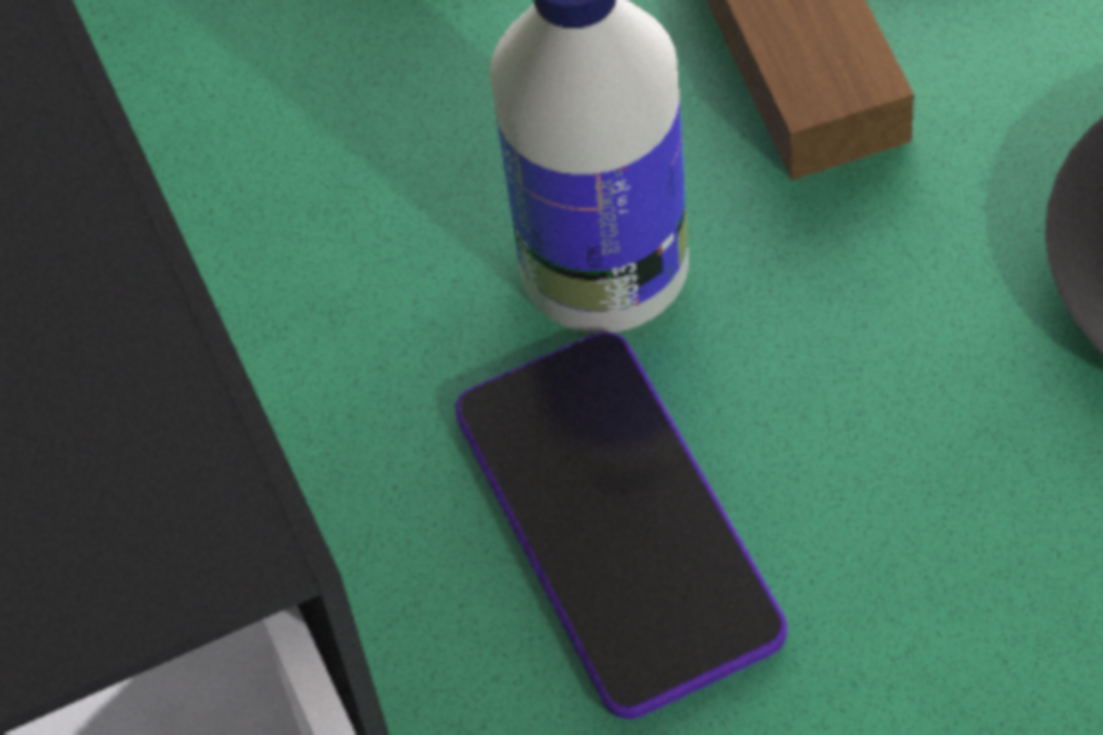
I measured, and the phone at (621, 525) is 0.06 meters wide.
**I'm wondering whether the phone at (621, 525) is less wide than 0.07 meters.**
Yes.

